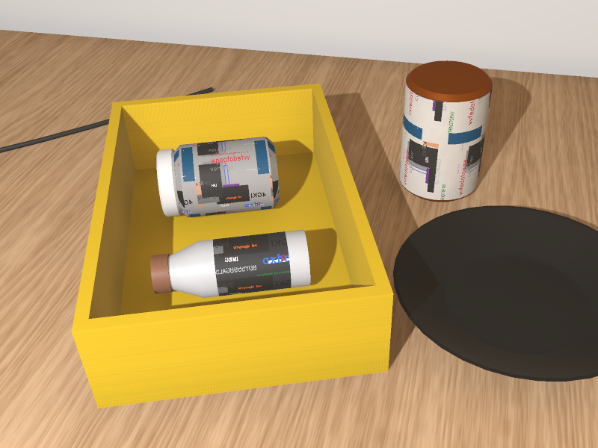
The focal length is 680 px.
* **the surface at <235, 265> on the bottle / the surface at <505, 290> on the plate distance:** 211 millimetres
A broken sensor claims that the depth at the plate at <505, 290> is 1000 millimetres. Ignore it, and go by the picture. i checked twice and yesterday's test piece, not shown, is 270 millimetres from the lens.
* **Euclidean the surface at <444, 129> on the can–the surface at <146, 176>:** 294 millimetres
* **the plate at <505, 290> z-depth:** 532 millimetres
